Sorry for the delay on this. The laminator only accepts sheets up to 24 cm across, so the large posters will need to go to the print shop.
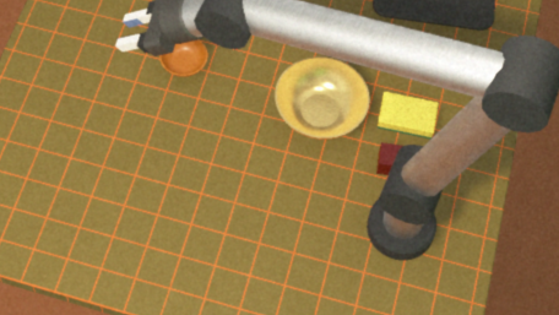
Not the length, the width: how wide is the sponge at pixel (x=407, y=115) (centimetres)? 6 cm
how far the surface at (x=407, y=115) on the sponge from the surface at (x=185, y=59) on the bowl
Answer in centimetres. 40 cm
